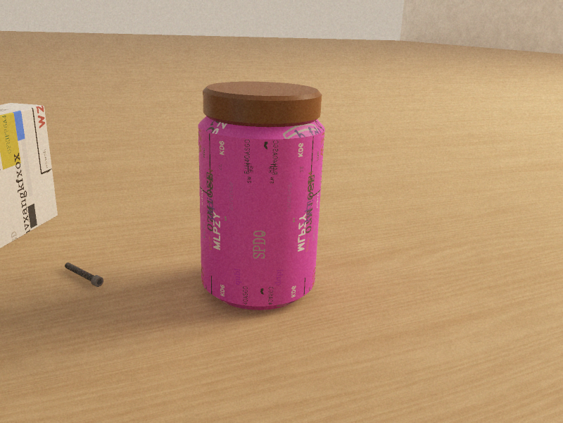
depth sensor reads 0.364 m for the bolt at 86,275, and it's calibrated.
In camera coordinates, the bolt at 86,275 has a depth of 0.364 m.
